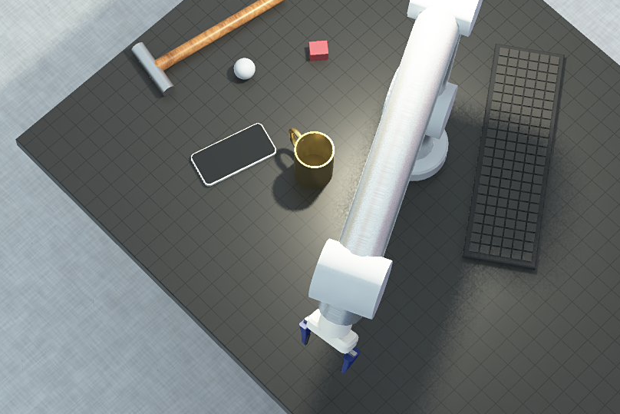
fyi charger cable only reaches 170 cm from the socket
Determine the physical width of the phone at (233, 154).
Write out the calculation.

Distance ≈ 339.2 cm
Edges: (225, 138), (241, 171)
Size in the image = sqrt((241 - 225)^2 + (171 - 138)^2) = 37 px
Focal length ≈ 1860 px
Physical size = distance * size in the image / focal length = 339.2 * 37 / 1860 = 6.7 cm
